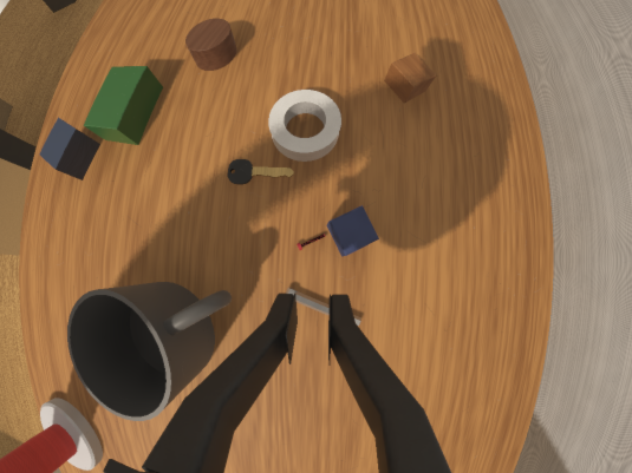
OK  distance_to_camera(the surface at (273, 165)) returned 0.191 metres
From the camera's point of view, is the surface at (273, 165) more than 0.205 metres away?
No.
